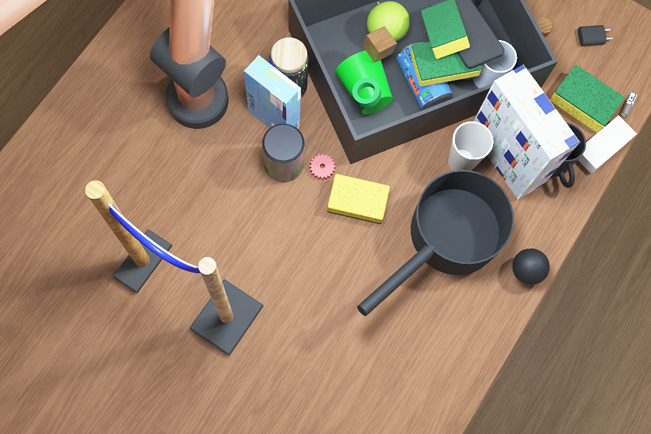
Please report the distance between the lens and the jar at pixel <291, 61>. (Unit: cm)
154 centimeters
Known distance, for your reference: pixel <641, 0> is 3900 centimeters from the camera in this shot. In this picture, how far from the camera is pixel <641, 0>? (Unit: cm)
Roughly 274 centimeters. The 3900 centimeters figure must have the wrong number or unit.
